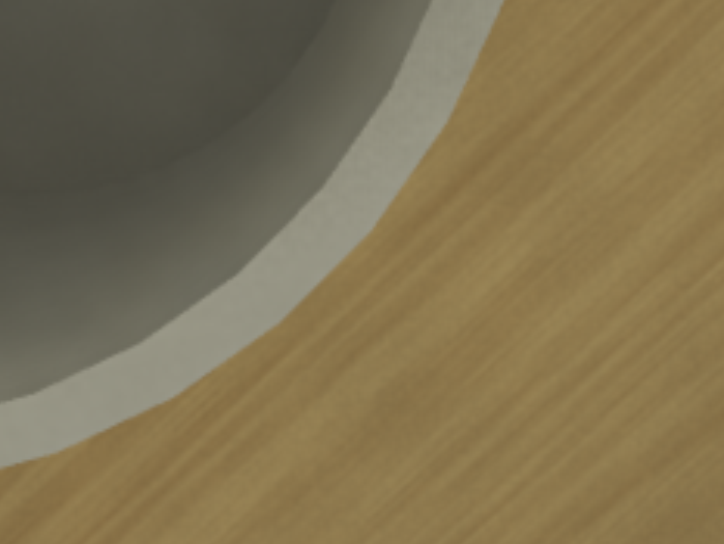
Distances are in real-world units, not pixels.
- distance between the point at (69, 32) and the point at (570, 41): 2 in
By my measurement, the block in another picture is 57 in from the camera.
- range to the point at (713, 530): 7 in
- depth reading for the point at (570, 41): 6 in
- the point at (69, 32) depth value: 6 in
